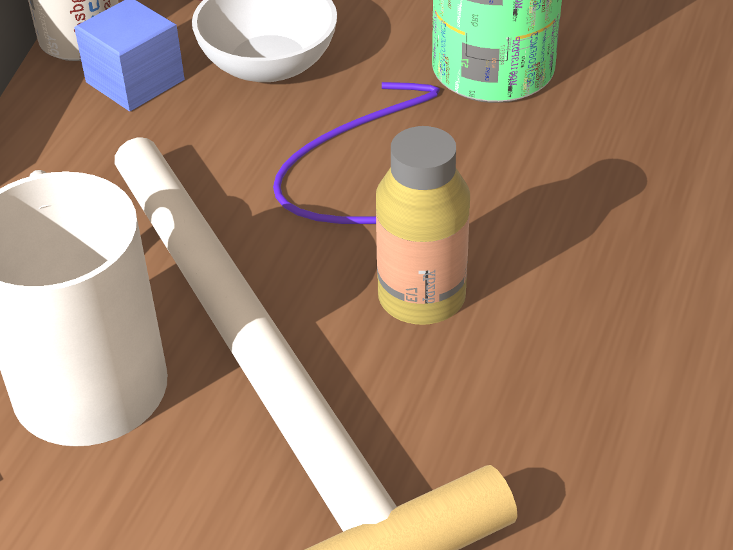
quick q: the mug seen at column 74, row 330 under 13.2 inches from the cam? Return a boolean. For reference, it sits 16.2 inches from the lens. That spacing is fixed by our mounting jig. false
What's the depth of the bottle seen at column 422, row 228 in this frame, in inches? 17.8
